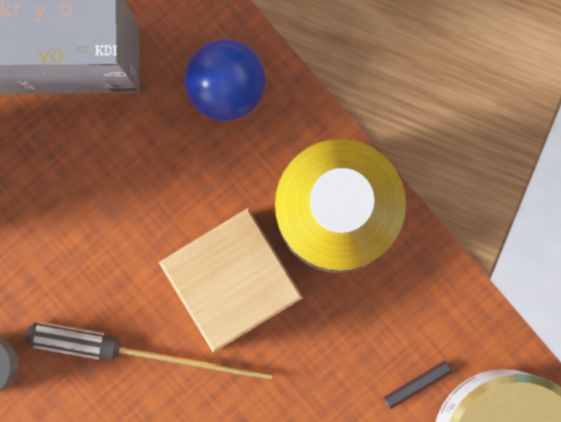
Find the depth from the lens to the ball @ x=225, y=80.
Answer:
~1.43 metres
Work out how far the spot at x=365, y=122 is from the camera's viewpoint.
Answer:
~1.47 metres
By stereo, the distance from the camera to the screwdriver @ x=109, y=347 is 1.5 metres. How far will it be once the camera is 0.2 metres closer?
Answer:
1.3 metres
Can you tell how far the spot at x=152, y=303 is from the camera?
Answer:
~1.51 metres
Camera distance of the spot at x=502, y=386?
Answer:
~1.4 metres
